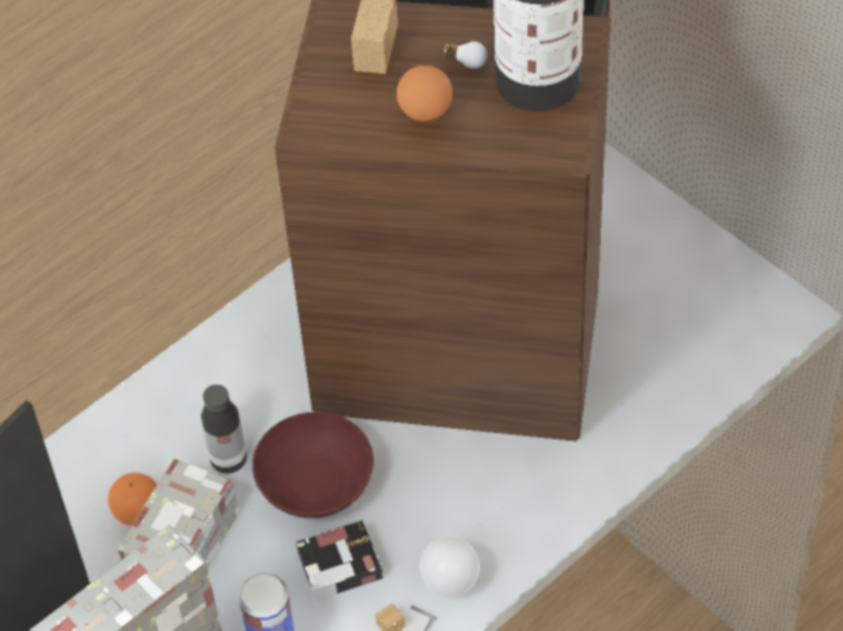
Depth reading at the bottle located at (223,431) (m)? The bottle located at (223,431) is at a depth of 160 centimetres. 1.6 m
